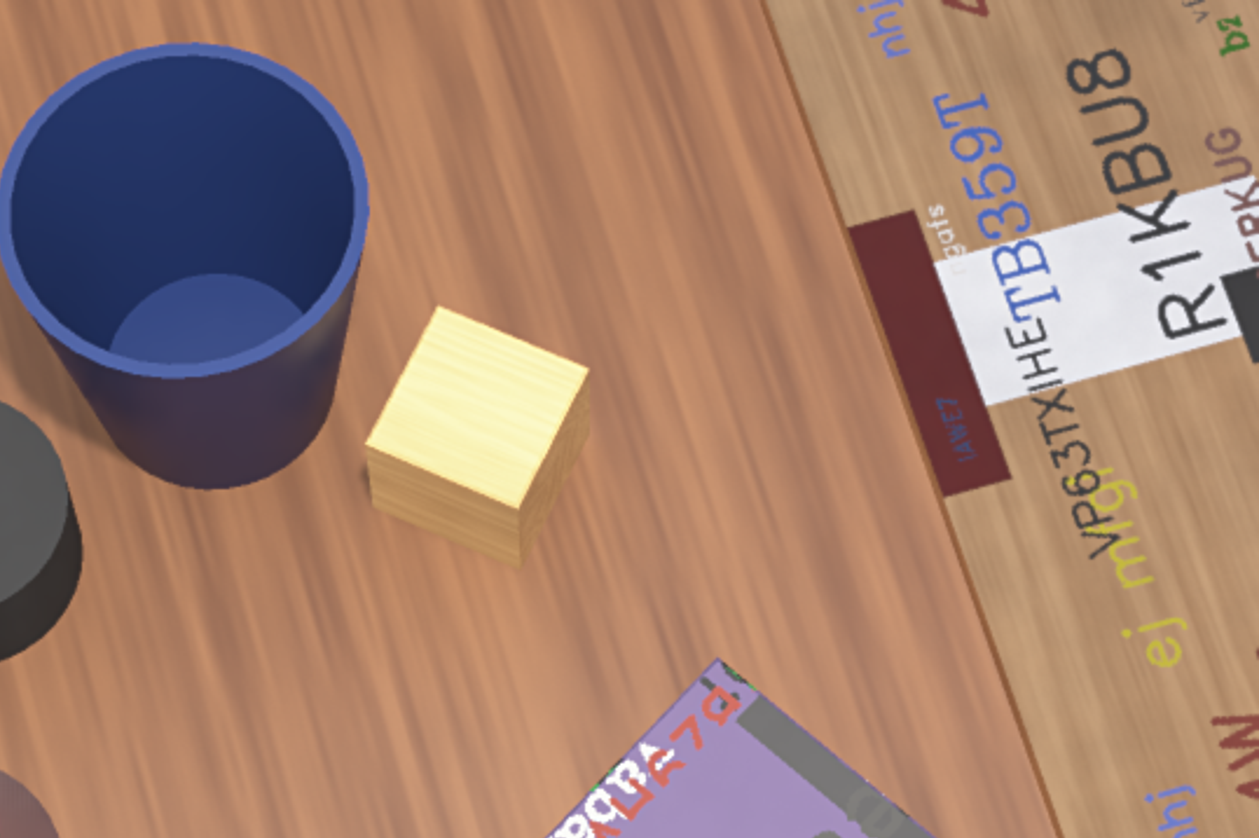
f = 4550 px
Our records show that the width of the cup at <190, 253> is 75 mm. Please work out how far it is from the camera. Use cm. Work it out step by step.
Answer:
Real size ≈ 7.5 cm (given)
Opposite edges: (57, 351), (359, 155)
Size in pixels = sqrt((359 - 57)^2 + (351 - 155)^2) = 360 px
Distance = focal length * real size / size in pixels = 4550 * 7.5 / 360 = 94.8 cm
